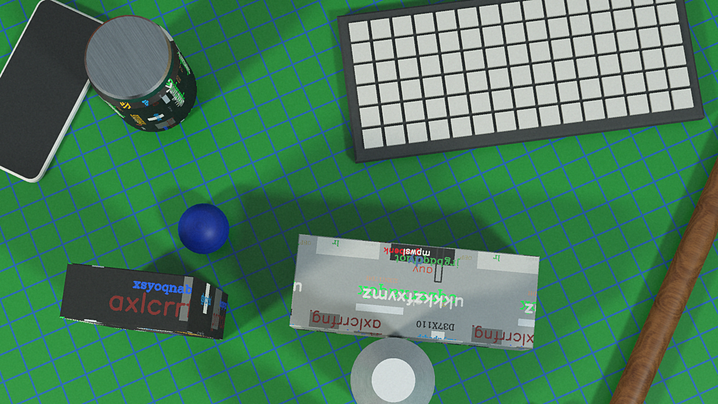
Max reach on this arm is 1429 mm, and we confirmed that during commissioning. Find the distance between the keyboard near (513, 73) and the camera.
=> 992 mm
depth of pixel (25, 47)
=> 1013 mm
